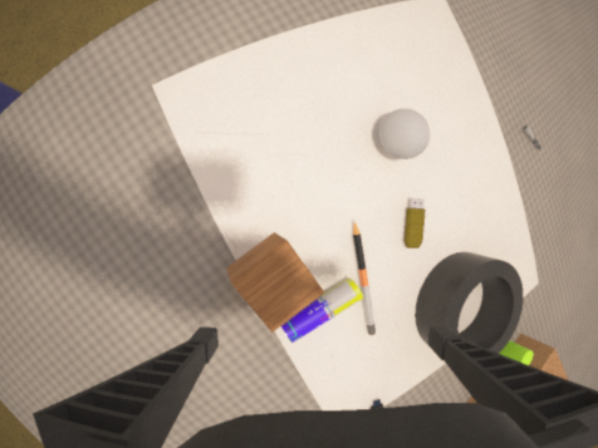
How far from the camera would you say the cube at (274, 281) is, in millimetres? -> The depth is 232 millimeters.
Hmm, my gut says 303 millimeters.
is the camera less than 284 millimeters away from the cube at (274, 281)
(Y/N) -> Y.
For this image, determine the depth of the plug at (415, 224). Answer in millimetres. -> Approximately 299 millimeters.
